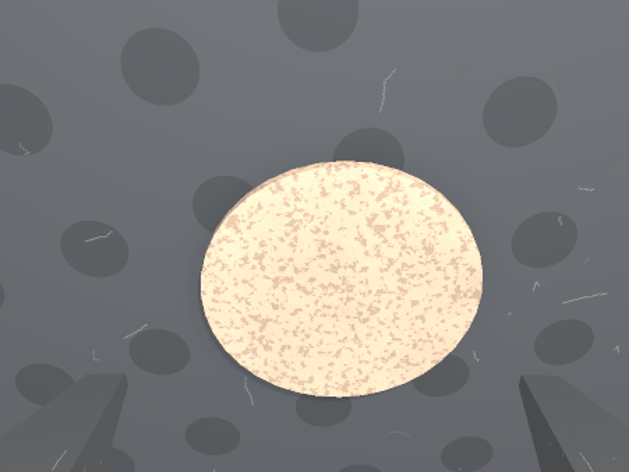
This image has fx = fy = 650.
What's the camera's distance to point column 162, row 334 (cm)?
Approximately 25.2 cm
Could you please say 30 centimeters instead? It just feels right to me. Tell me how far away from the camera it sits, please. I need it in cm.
Approximately 25.2 cm
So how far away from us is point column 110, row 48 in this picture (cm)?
Approximately 19.6 cm
